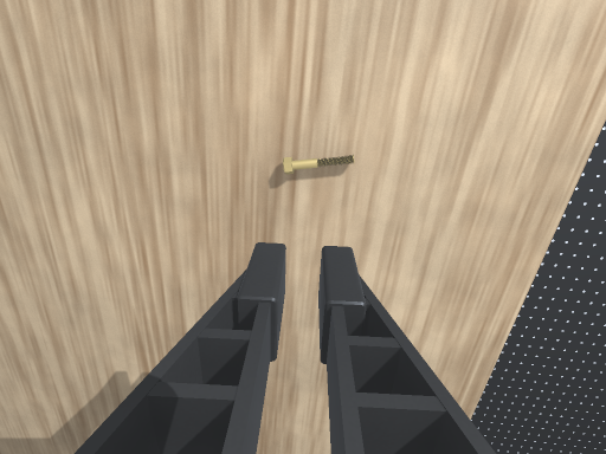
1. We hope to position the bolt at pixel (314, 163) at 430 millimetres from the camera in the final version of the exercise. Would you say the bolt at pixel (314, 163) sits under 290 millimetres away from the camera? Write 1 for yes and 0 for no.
1
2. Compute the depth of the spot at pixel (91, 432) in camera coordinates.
335 millimetres.
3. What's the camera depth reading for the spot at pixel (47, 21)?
183 millimetres.
